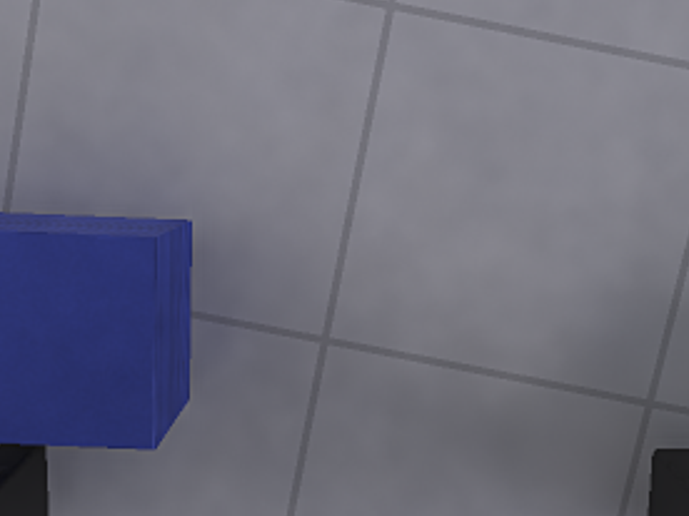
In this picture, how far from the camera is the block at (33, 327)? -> approximately 4 in
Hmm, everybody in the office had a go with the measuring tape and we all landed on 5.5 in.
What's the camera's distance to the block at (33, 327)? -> 5.5 in
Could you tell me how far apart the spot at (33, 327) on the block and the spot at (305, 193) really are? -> approximately 2.4 in
